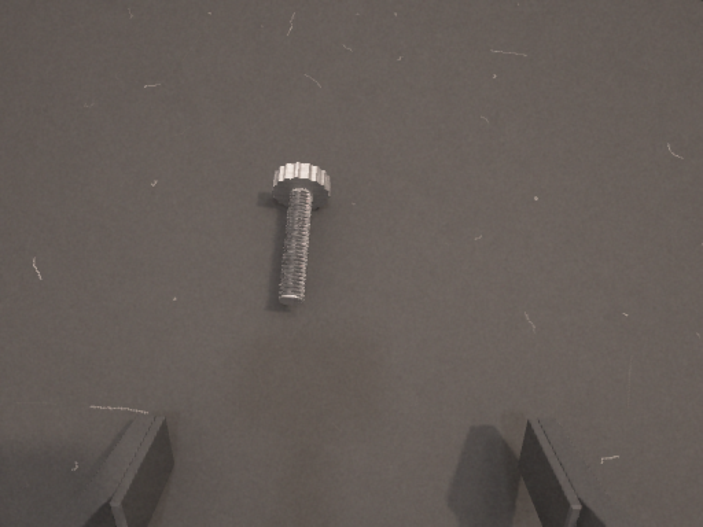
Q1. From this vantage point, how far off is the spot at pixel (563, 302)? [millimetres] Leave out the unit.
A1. 154

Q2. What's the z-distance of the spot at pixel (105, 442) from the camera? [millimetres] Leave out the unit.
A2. 126

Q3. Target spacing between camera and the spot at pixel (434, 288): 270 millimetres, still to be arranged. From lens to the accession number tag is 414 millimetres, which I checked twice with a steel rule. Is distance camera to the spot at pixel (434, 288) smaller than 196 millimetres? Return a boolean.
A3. true

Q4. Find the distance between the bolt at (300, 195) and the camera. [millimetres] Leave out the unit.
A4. 149

